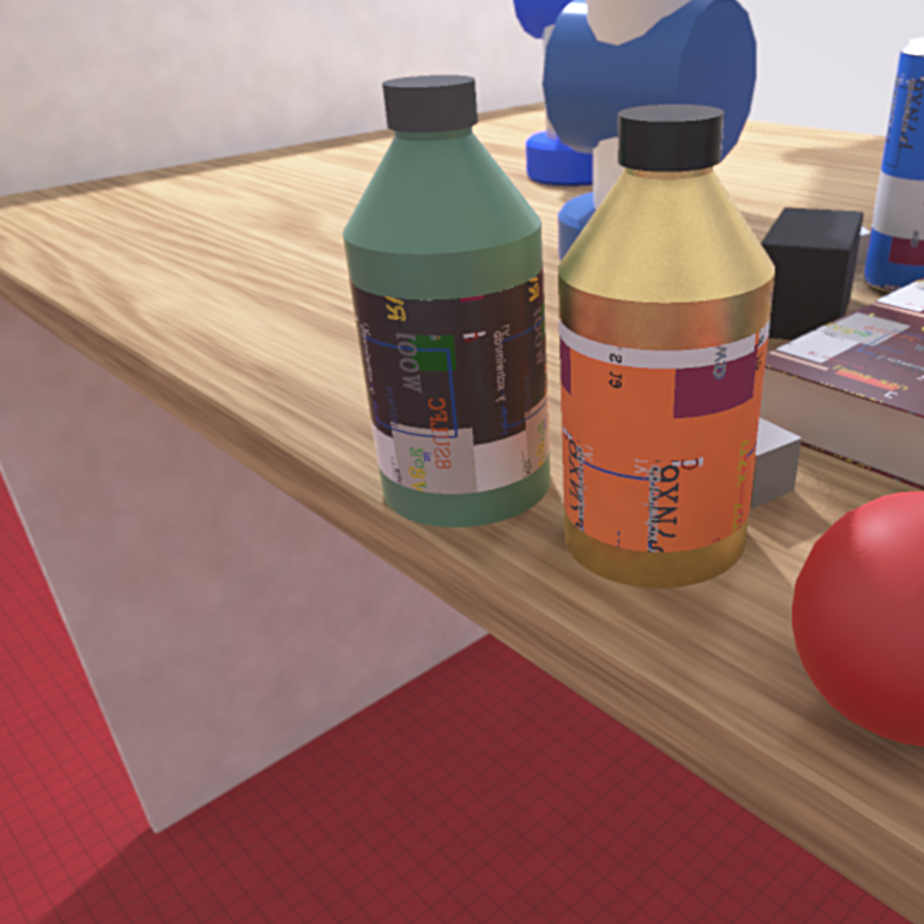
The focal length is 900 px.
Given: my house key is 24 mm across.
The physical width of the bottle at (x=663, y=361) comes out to 63 mm.
